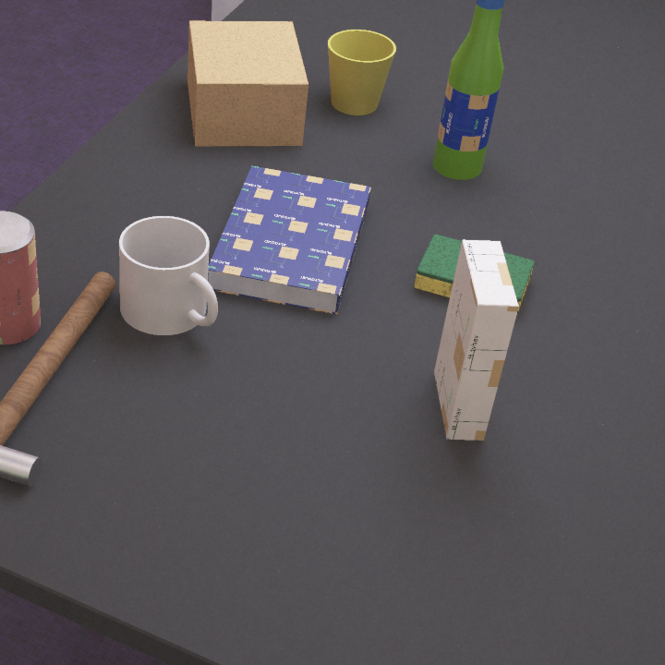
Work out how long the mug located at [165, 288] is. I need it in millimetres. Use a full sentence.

The overall length of the mug located at [165, 288] works out to 122 millimetres.

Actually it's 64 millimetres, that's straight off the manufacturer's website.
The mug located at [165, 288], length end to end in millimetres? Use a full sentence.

The overall length of the mug located at [165, 288] works out to 64 millimetres.

